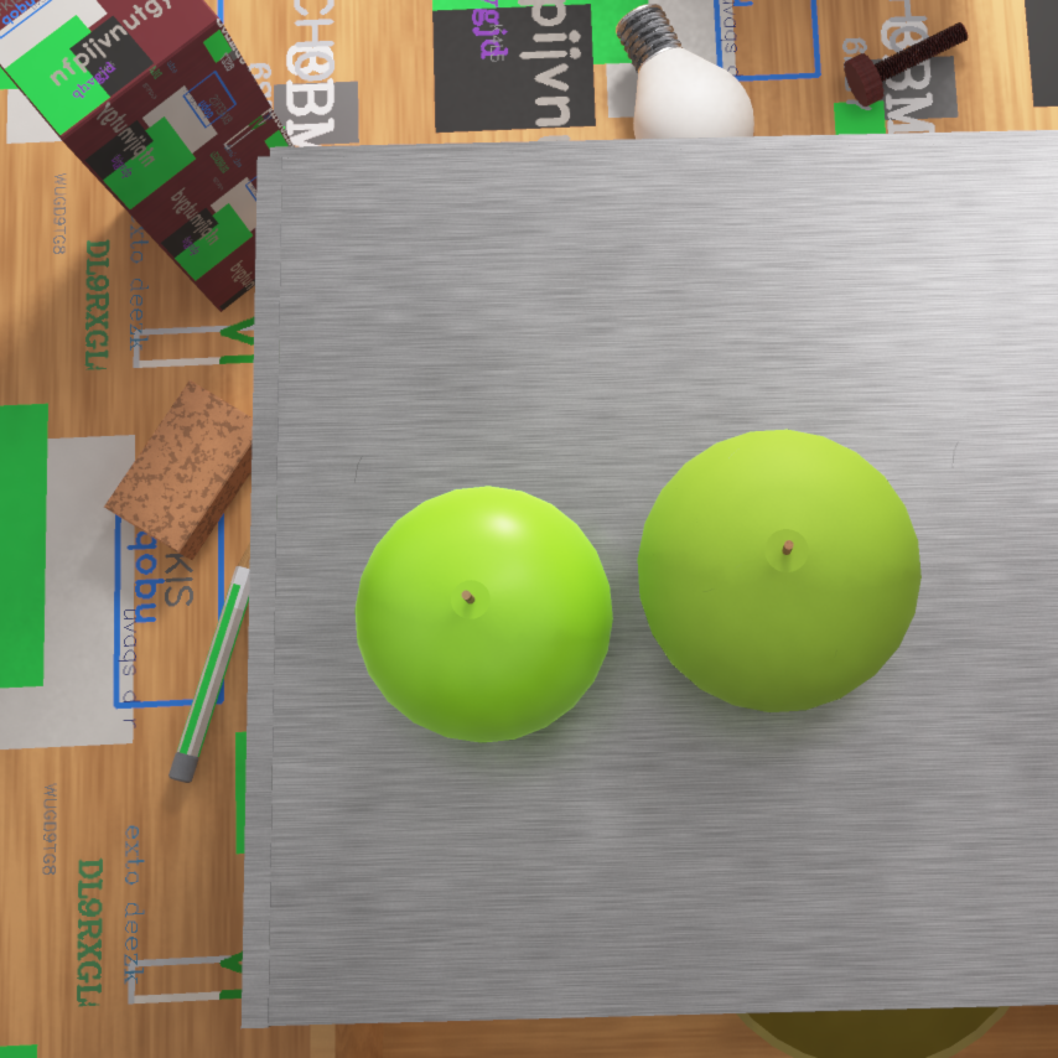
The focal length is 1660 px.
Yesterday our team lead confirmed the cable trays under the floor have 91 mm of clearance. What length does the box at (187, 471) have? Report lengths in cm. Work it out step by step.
Distance from the camera ≈ 76.6 cm
Endpoints: (148, 533), (232, 406)
Size in the image = √((232 − 148)² + (533 − 406)²) = 152 px
Real size = distance from the camera × size in the image / focal length = 76.6 × 152 / 1660 = 7.0 cm
